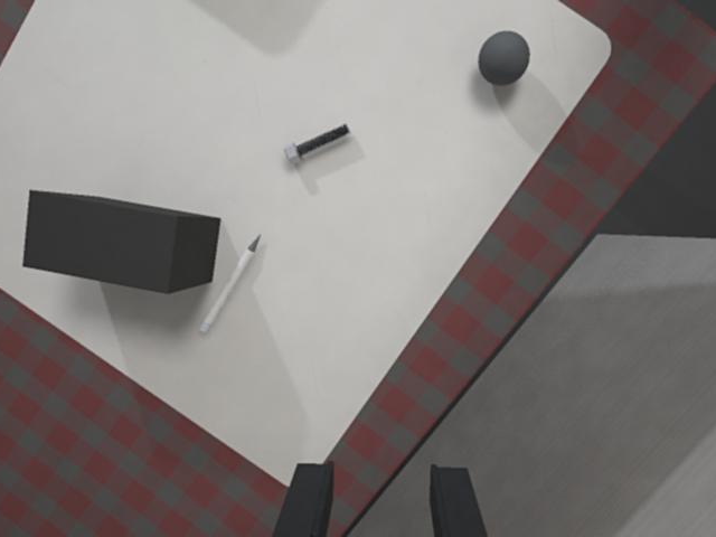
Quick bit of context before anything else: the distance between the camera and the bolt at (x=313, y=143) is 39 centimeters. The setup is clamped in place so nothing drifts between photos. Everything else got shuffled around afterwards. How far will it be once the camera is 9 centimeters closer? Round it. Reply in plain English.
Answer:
Going by the figure you gave, it's 30 centimeters.
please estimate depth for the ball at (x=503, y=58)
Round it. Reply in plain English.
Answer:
34 centimeters from the camera.
